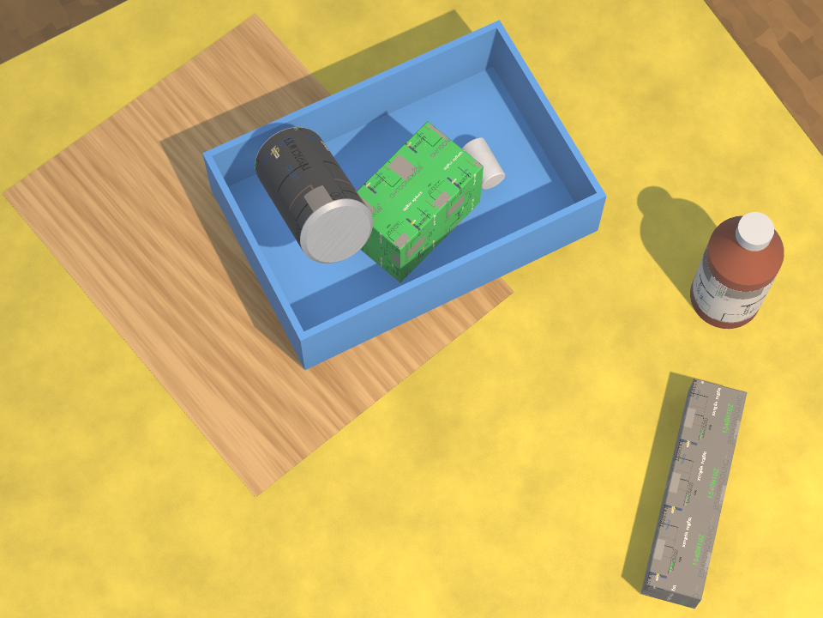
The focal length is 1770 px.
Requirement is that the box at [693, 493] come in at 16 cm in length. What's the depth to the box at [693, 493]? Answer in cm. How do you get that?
True size ≈ 19.3 cm
Edge pixels: (669, 602), (720, 385)
Size in the image = √((720 − 669)² + (602 − 385)²) = 223 px
Distance = focal length × true size ÷ size in the image = 1770 × 19.3 ÷ 223 = 153.2 cm
